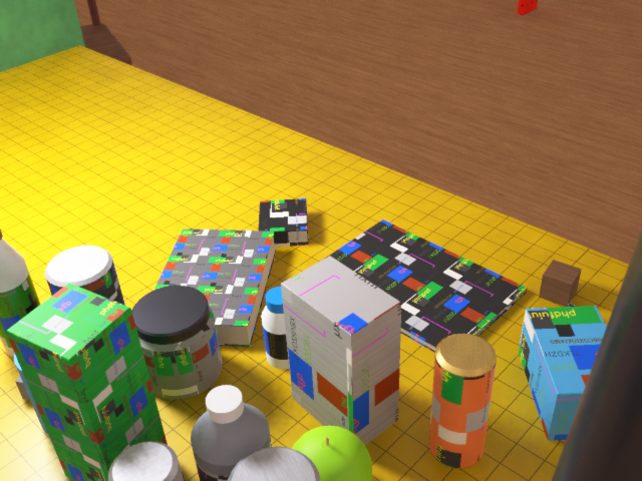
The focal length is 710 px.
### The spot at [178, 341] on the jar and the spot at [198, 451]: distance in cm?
15.5 cm

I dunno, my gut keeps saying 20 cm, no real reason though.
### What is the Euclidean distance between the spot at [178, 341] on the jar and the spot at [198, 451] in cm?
15.5 cm

